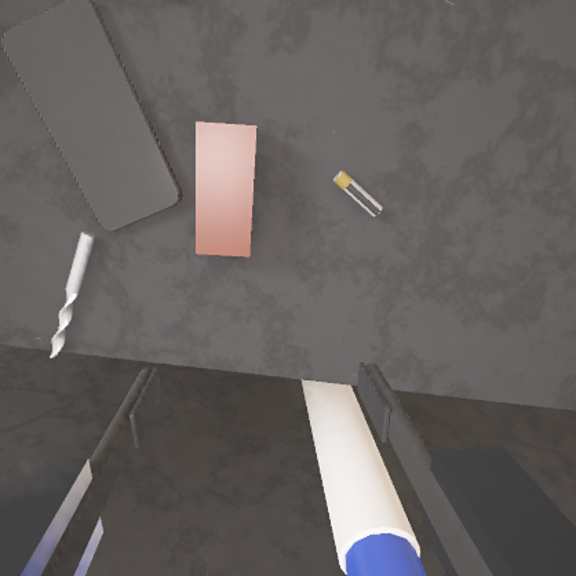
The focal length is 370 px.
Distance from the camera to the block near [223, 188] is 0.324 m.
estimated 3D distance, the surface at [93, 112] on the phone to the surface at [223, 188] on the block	0.133 m
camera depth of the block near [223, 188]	0.324 m
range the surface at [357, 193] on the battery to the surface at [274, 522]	0.608 m
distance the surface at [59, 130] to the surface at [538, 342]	0.536 m
